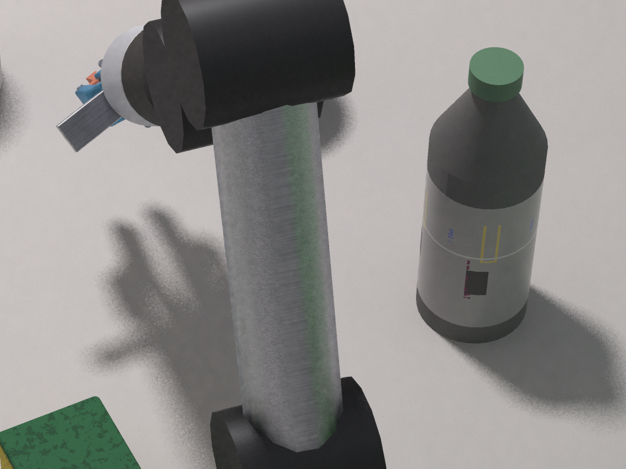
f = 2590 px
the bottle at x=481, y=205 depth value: 5 ft
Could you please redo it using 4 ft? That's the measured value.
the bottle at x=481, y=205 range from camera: 4 ft
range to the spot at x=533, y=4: 5 ft
